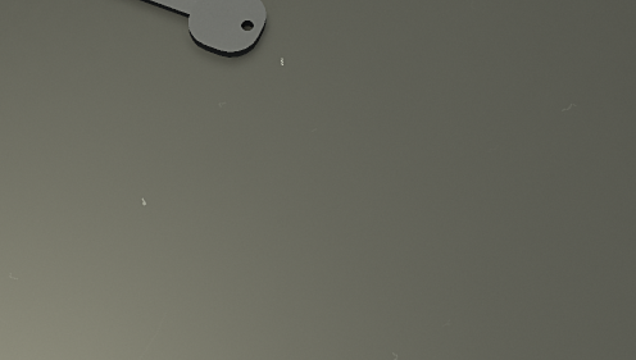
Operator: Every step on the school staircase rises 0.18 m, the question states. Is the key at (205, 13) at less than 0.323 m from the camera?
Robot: No.
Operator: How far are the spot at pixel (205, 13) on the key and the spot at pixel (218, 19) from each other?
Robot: Around 0.005 m, point to point.
